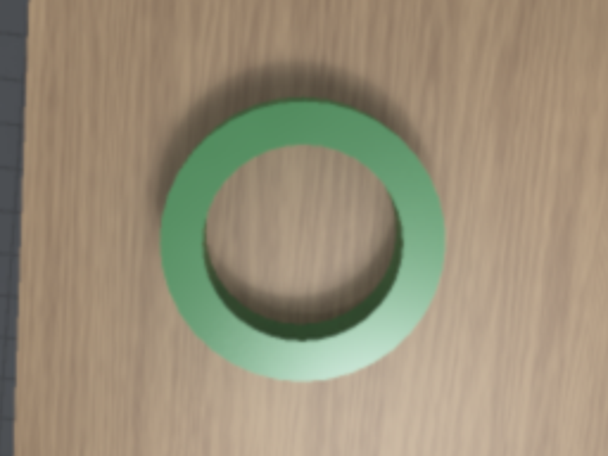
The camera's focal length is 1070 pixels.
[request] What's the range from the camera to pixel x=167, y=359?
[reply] 43.6 centimeters.
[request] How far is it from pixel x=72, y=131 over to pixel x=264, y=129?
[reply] 7.9 centimeters.
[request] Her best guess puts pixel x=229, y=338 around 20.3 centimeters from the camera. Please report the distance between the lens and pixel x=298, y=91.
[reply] 41.6 centimeters.
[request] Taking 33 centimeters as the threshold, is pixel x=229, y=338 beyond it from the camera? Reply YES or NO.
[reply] YES.
